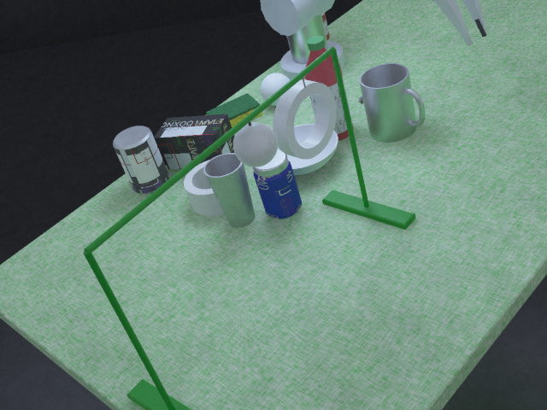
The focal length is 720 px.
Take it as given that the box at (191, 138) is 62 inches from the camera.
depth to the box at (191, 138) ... 62 inches
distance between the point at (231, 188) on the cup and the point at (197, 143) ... 10.4 inches
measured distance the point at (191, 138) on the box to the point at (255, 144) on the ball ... 21.9 inches
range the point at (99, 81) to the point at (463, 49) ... 125.7 inches
